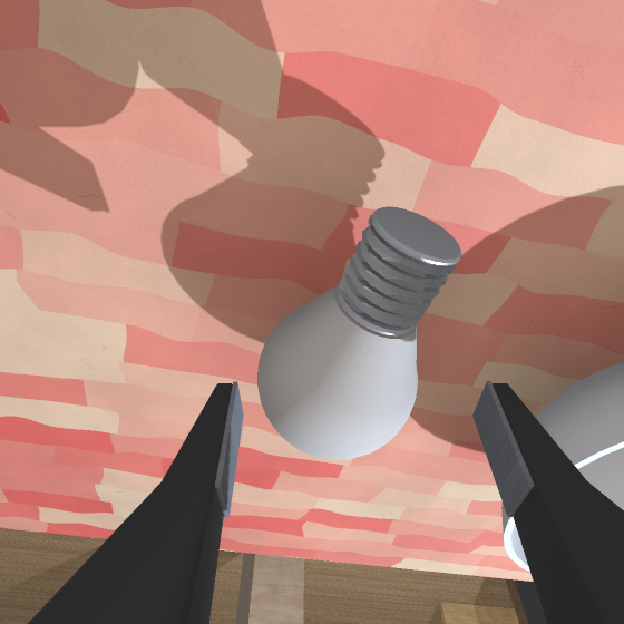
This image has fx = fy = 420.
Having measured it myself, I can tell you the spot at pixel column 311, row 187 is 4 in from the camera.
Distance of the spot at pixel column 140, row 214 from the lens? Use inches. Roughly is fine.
4 in

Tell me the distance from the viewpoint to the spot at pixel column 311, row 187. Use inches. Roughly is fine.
4 in

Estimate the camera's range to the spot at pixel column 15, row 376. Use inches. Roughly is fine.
6 in

